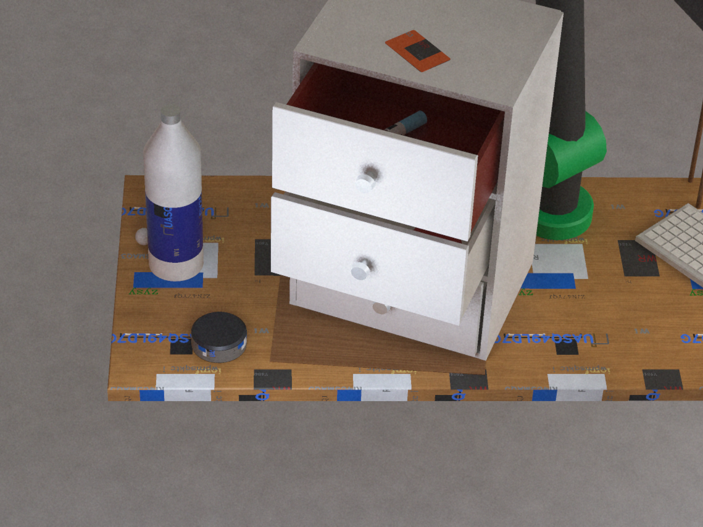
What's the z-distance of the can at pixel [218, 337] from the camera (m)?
That's 3.1m.
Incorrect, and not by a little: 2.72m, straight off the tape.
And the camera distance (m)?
You said it's 2.72m.
